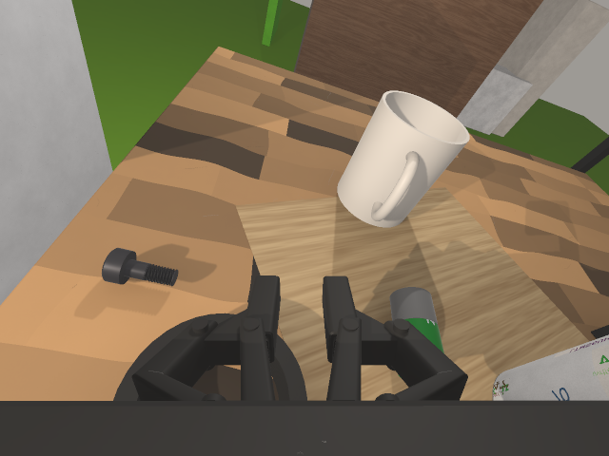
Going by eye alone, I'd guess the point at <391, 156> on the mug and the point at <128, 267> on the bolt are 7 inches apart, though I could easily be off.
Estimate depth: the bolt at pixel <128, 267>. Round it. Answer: I'd say 7 inches.
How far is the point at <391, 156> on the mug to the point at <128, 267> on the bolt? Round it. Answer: Close to 9 inches.
